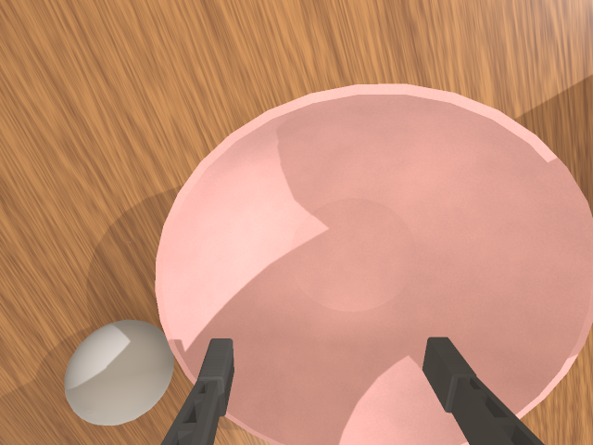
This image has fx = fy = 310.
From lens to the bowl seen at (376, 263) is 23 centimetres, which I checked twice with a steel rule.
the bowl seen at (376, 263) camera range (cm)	23
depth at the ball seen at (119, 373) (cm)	21
